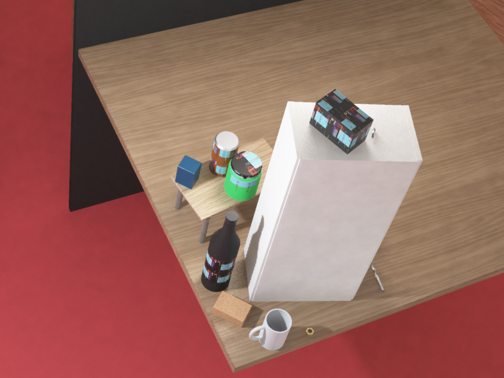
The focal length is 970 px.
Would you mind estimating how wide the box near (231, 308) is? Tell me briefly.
The physical width of the box near (231, 308) comes out to 6 cm.
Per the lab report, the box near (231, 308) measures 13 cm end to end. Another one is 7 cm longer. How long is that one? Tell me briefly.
It works out to 20 cm.
